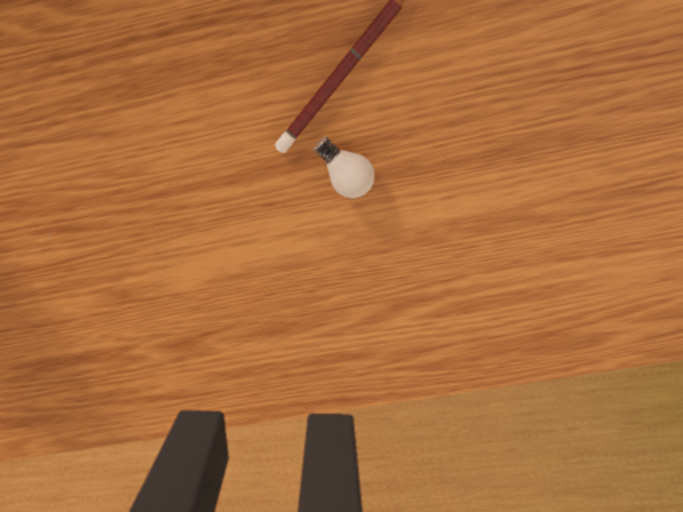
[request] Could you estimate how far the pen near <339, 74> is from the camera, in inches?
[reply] 12in
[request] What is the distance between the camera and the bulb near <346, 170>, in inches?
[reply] 12.3in
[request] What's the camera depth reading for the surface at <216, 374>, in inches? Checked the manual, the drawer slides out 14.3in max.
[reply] 16.3in
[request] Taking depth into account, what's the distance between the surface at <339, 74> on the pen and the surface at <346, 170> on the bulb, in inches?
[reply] 2.1in
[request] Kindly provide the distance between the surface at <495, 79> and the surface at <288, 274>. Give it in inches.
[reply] 7in
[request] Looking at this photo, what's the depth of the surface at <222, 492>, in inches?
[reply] 58.9in
